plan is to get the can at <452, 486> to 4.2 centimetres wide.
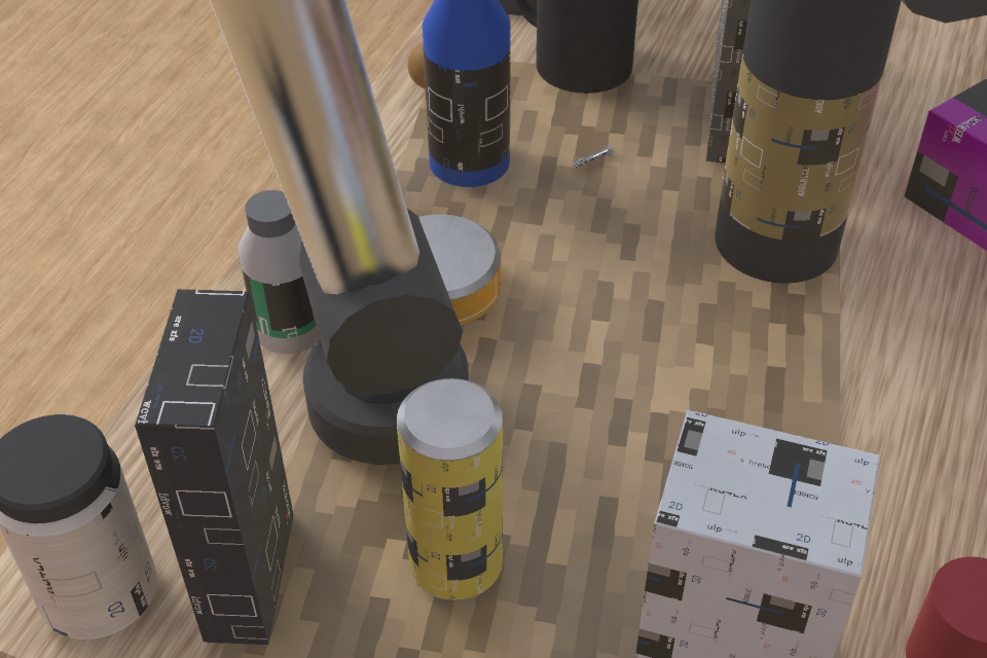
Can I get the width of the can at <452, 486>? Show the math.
Distance: about 67.4 cm
Opposite edges: (403, 489), (502, 489)
Size in pixels = 502 - 403 = 99 px
Focal length: about 1310 px
True size = distance * size in pixels / focal length = 67.4 * 99 / 1310 = 5.1 cm
